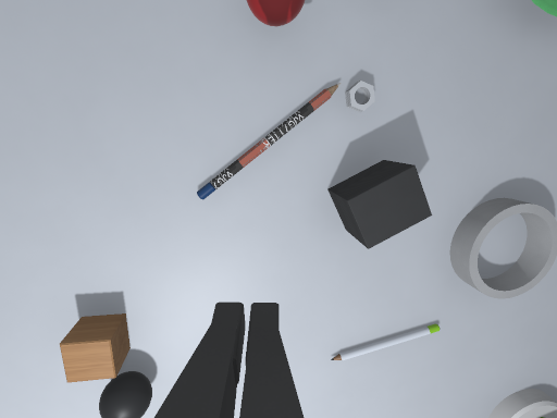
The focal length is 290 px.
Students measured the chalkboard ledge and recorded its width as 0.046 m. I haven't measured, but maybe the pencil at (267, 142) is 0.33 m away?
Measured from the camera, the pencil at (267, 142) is 0.22 m away.
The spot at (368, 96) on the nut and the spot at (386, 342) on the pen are 0.23 m apart.
